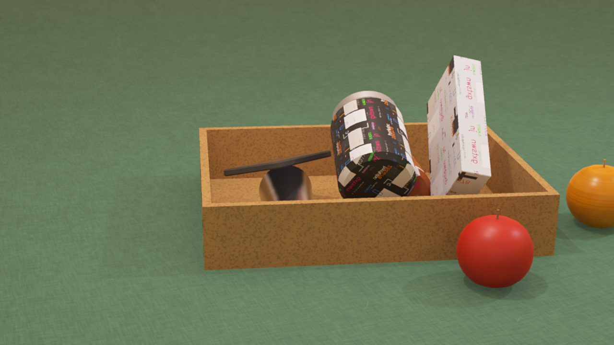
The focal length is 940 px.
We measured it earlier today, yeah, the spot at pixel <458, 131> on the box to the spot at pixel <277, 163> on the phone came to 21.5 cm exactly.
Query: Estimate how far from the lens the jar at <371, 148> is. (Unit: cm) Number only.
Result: 104.9
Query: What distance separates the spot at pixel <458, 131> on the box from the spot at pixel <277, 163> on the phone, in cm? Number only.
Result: 21.5
